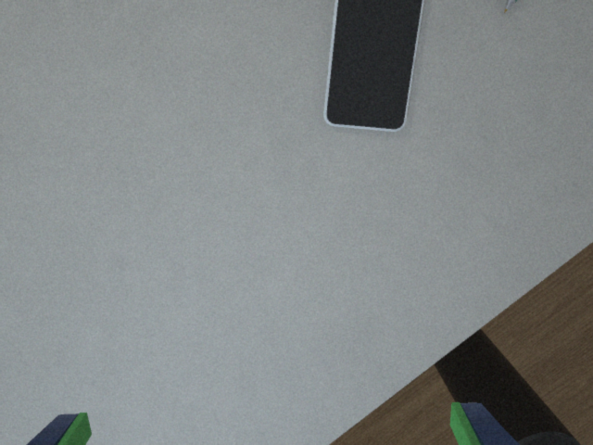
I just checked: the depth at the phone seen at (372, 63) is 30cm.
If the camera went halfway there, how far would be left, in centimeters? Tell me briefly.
Going by the figure you gave, it's 15cm.
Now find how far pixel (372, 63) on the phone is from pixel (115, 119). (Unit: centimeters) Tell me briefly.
18.7cm
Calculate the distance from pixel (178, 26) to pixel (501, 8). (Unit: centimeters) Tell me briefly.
It comes to 22.3cm.
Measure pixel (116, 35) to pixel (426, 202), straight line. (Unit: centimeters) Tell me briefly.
I get 25.4cm.
